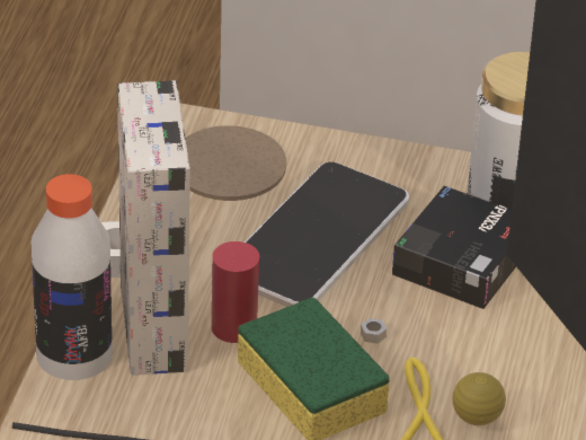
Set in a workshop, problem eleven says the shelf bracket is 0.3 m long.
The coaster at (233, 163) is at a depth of 2 m.
